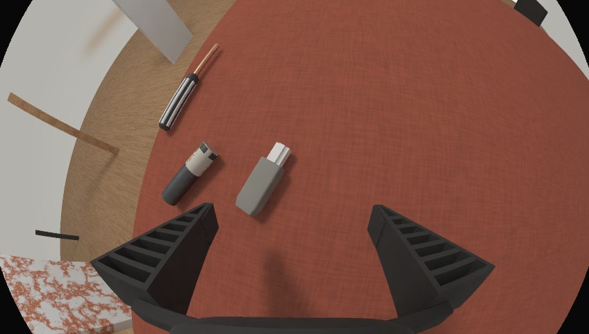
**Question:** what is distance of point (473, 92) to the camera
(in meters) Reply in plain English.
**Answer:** Point (473, 92) has a depth from the camera of 0.128 meters.

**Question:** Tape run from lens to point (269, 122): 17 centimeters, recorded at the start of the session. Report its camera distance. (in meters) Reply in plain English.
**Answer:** The distance between the lens and point (269, 122) is 0.17 meters.

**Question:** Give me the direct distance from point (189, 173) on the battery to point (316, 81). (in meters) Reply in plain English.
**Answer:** A straight line from point (189, 173) on the battery to point (316, 81) would be 0.146 meters long.

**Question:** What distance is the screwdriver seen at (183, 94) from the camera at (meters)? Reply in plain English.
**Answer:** The screwdriver seen at (183, 94) sits 0.194 meters from the camera.

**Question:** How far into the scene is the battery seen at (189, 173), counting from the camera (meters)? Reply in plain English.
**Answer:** The depth of the battery seen at (189, 173) is 0.155 meters.

